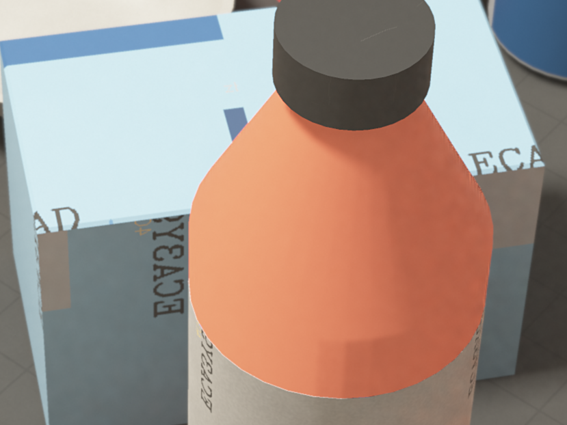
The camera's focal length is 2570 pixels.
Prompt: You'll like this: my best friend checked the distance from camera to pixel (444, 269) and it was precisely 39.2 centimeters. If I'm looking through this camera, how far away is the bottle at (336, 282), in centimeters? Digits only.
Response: 38.6

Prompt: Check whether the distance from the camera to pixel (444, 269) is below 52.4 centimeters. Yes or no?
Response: Yes.

